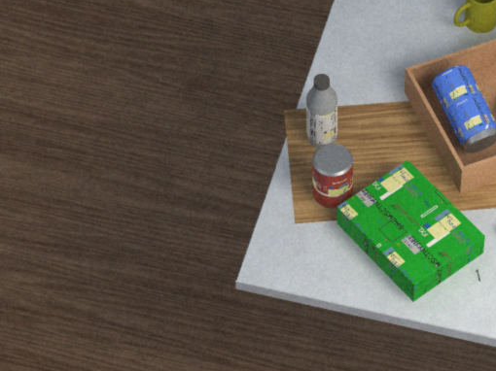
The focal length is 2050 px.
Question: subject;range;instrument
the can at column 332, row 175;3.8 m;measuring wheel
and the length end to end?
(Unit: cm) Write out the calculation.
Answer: Distance from the camera ≈ 380.0 cm (your figure)
Endpoints: (332, 144), (332, 208)
Size in pixels = 208 - 144 = 64 px
Physical size = distance from the camera × size in pixels / focal length = 380.0 × 64 / 2050 = 11.9 cm
